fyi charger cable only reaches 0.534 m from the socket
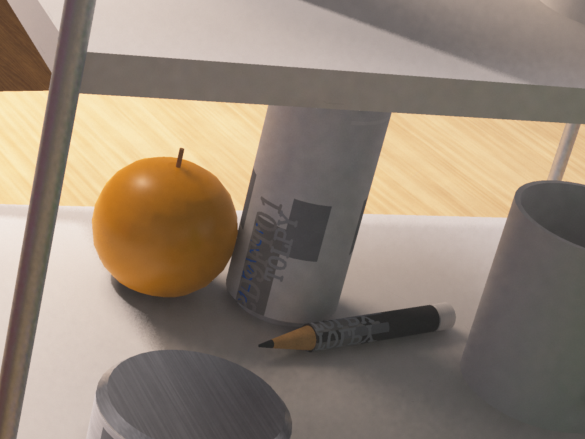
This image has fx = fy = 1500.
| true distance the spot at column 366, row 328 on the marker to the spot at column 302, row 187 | 0.086 m. |
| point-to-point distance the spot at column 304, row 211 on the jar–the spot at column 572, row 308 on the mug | 0.139 m. |
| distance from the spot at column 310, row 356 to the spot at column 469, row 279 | 0.159 m. |
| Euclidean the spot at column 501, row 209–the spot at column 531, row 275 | 0.299 m. |
